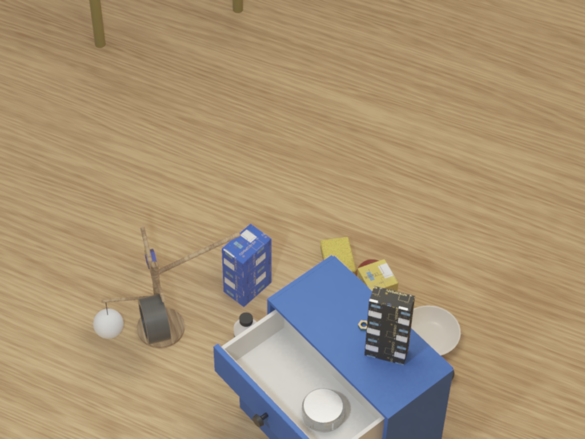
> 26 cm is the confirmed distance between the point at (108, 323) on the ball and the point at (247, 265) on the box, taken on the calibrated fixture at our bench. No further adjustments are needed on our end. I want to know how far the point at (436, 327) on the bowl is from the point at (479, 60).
The distance from the point at (436, 327) on the bowl to the point at (479, 60) is 67 cm.
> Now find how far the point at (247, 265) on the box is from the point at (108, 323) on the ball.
The direct distance between the point at (108, 323) on the ball and the point at (247, 265) on the box works out to 26 cm.
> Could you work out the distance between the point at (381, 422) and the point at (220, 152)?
The point at (381, 422) and the point at (220, 152) are 82 cm apart.
